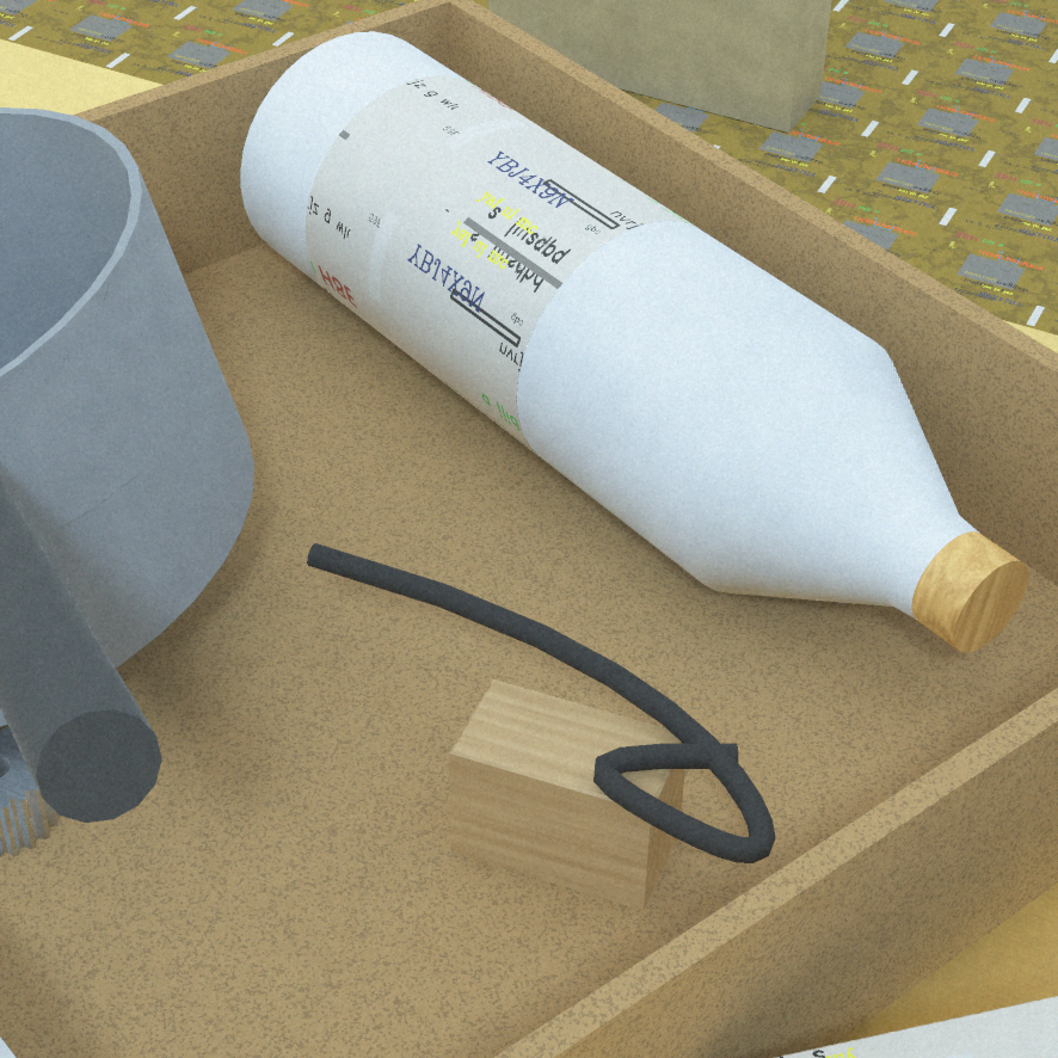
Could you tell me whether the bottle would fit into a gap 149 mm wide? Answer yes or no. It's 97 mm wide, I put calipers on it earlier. yes
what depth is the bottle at 703 mm.
